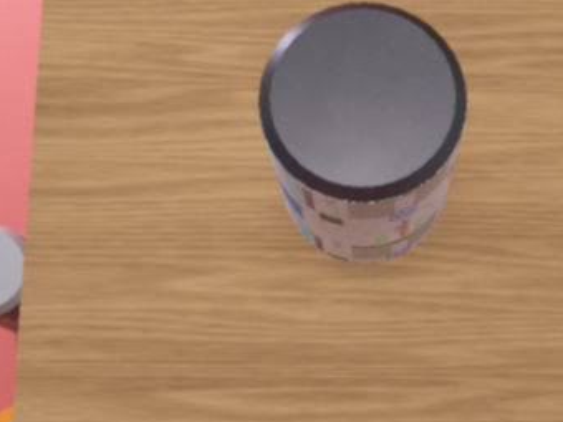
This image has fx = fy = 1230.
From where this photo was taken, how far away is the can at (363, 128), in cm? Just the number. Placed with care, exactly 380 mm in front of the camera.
38
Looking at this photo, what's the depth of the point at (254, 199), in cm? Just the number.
50.3
